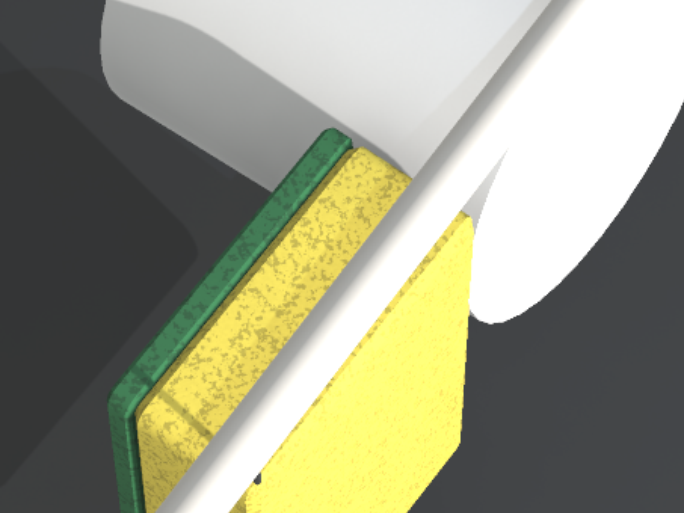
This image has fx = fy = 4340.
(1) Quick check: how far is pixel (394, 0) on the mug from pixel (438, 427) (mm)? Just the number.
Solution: 104
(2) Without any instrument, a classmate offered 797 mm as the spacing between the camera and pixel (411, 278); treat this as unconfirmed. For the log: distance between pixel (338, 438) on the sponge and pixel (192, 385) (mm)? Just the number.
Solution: 35
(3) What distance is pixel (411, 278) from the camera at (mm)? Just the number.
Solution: 822
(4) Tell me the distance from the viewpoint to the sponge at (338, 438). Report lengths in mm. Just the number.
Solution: 831
